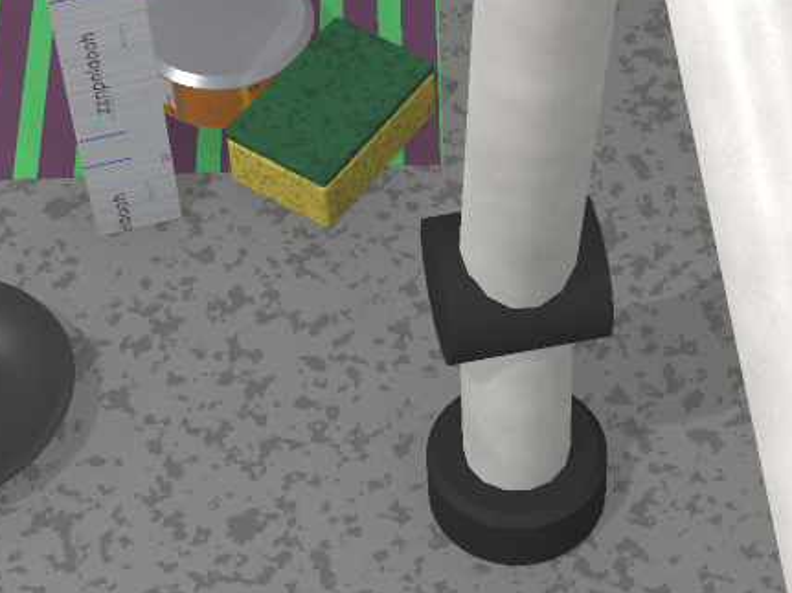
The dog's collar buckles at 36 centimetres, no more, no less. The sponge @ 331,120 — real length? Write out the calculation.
Distance from the camera ~ 110.4 cm
Opposite edges: (263, 193), (397, 47)
Size in pixels = sqrt((397 - 263)**2 + (193 - 47)**2) = 198 px
Focal length ~ 2430 px
True size = distance from the camera * size in pixels / focal length = 110.4 * 198 / 2430 = 9.0 cm
